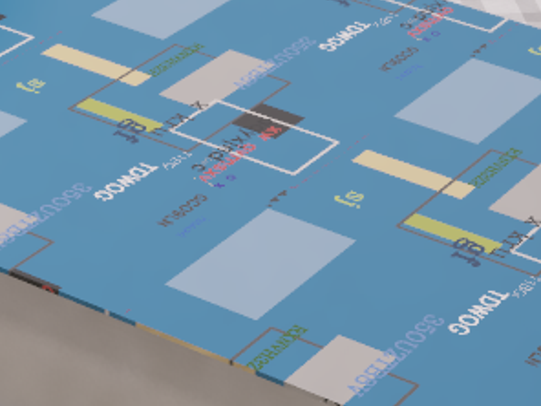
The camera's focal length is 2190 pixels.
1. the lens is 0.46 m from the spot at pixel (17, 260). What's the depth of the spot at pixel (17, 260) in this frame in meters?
0.46 m.
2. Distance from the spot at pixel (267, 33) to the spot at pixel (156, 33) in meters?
0.028 m.
